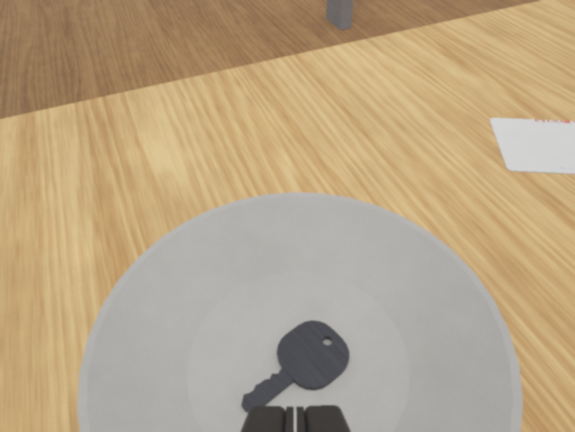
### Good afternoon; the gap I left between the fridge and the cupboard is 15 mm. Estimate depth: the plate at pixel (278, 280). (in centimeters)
approx. 20.9 cm

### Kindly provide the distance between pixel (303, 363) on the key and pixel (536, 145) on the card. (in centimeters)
approx. 20.5 cm

